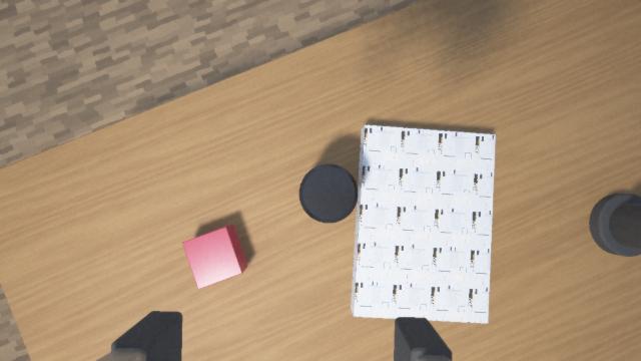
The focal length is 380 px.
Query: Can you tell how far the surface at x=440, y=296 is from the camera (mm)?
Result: Around 500 mm.
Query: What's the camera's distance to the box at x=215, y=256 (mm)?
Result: Around 471 mm.
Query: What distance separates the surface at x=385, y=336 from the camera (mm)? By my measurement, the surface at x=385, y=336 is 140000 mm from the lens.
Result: That 140000 mm doesn't fit this picture. I'd estimate 528 mm.
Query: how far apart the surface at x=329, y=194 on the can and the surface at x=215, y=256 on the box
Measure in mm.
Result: Around 173 mm.
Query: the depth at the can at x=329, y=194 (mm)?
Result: Around 412 mm.
